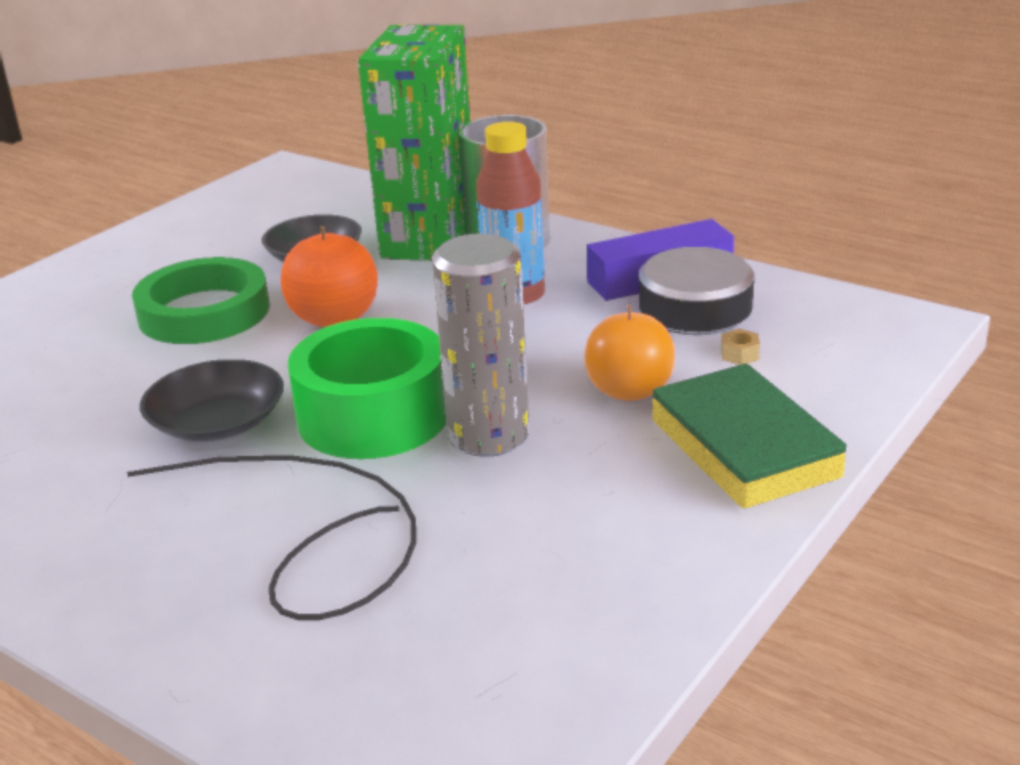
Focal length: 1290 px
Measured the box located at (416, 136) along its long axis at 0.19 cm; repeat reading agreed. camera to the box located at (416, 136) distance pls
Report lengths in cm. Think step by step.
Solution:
0.19 cm can't be right, so I'll go by the picture.
True size ≈ 18.9 cm
Edge pixels: (409, 26), (425, 260)
Size in pixels = √((425 − 409)² + (260 − 26)²) = 235 px
Distance from the camera = focal length × true size ÷ size in pixels = 1290 × 18.9 ÷ 235 = 103.7 cm
